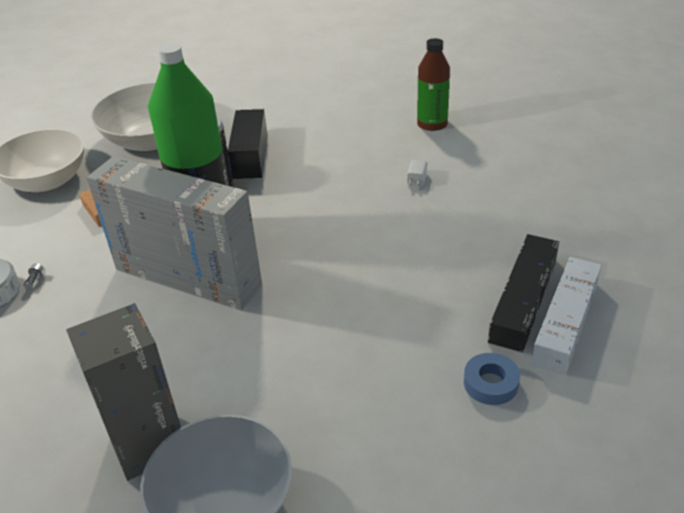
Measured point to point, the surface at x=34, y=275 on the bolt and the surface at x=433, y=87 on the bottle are 720 millimetres apart.
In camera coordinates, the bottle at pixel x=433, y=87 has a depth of 1333 millimetres.
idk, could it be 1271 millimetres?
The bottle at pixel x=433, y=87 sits 1333 millimetres from the camera.
